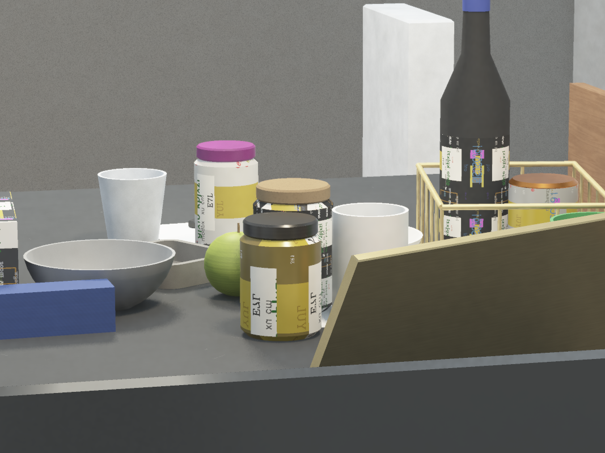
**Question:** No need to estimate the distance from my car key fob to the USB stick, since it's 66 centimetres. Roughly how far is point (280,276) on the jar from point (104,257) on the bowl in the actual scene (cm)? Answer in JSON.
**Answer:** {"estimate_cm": 30}

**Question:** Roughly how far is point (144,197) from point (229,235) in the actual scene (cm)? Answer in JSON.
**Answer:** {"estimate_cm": 25}

